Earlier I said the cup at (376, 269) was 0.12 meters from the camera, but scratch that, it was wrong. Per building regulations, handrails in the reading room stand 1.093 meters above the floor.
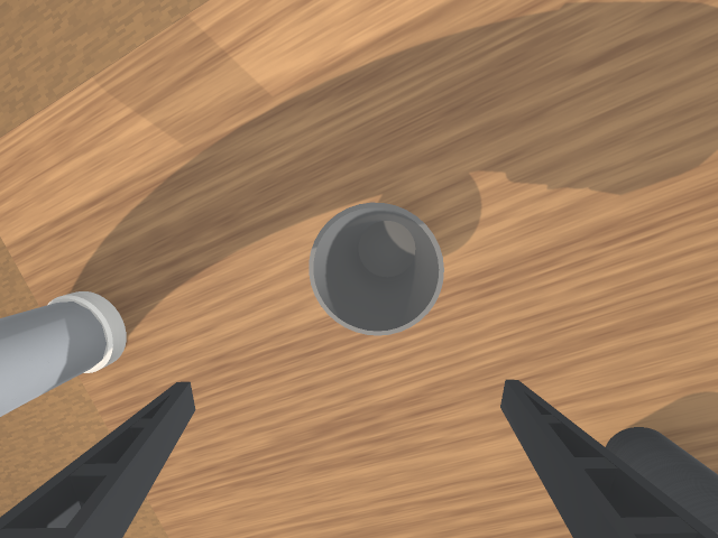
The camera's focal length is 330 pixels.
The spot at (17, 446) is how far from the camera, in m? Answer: Along the camera's viewing axis, the spot at (17, 446) is 1.756 meters out.
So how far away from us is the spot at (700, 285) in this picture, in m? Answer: The distance from the camera to the spot at (700, 285) is 0.273 meters.
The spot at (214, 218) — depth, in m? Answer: Measured from the camera, the spot at (214, 218) is 0.328 meters away.
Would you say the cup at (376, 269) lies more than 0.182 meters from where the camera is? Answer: yes
